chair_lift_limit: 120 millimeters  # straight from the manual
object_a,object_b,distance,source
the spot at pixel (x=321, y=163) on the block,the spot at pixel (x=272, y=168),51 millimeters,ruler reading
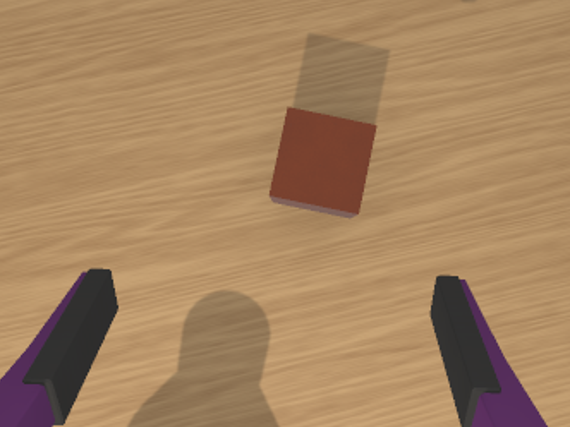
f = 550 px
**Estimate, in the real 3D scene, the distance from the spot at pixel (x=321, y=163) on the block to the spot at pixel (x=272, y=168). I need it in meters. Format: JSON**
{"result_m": 0.051}

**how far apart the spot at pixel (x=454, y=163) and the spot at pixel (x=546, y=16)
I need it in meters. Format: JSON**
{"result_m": 0.1}

